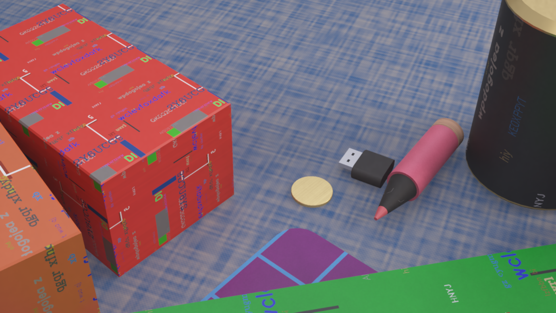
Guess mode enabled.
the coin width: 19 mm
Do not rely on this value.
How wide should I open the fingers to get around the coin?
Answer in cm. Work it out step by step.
Depth ≈ 40.0 cm
Endpoints: (291, 192), (332, 192)
Size in pixels = 332 − 291 = 41 px
Focal length ≈ 750 px
Actual size = depth × size in pixels / focal length = 40.0 × 41 / 750 = 2.2 cm
